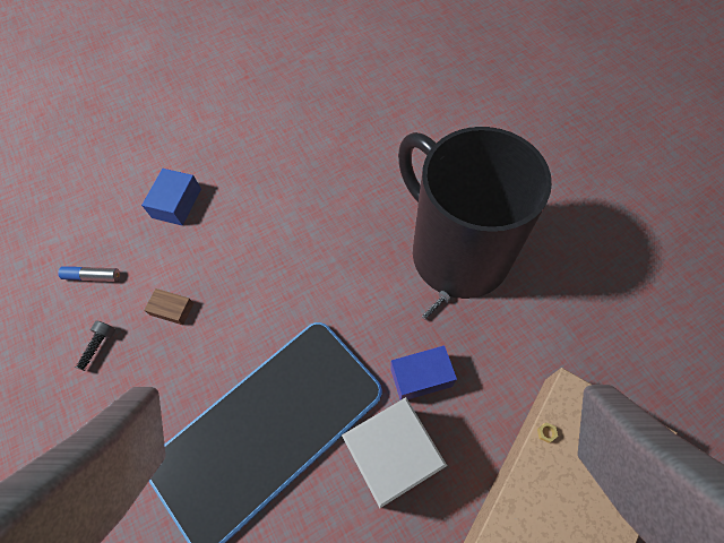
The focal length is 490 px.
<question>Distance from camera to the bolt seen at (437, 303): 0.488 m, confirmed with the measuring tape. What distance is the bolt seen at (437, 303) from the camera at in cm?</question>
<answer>The range from the camera to the bolt seen at (437, 303) is 48.8cm.</answer>
